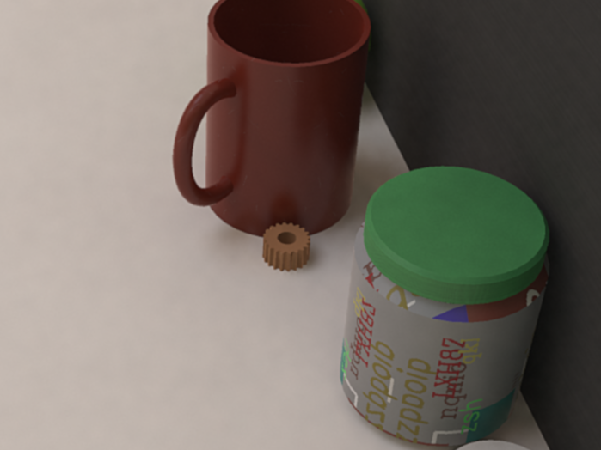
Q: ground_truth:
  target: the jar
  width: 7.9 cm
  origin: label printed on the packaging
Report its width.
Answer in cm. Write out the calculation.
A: Actual size ≈ 7.9 cm (given)
No estimate is needed, so the answer is 7.9 cm.
